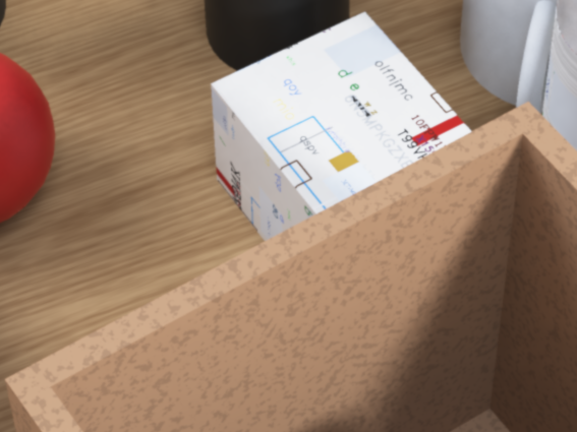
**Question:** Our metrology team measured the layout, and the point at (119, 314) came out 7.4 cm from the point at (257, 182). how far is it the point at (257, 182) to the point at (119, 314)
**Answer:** 7.4 cm

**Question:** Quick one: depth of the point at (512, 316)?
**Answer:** 73.3 cm

